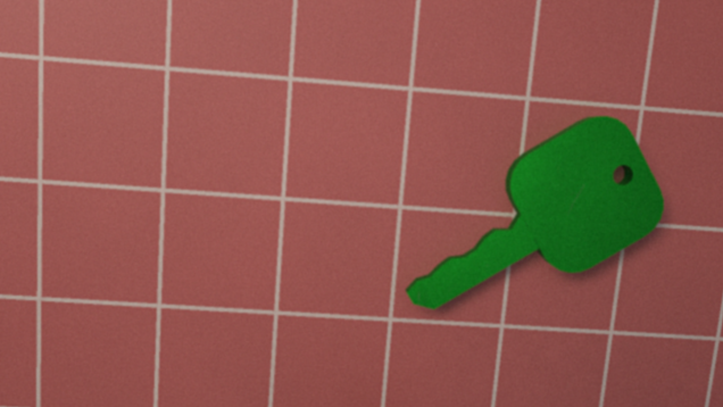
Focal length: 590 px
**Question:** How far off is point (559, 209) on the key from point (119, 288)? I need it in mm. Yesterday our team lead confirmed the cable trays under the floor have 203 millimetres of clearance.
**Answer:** 88 millimetres

